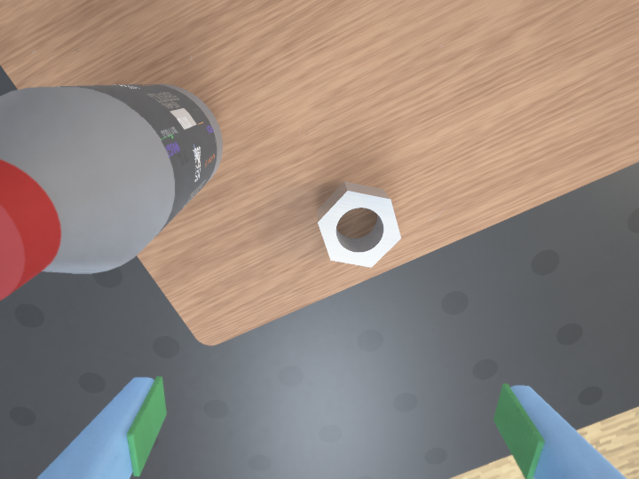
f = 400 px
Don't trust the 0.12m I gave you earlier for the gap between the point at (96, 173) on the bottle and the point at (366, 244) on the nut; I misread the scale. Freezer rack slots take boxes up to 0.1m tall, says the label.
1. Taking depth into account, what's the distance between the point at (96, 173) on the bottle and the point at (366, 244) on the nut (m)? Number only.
0.145
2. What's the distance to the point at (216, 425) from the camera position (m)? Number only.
0.28
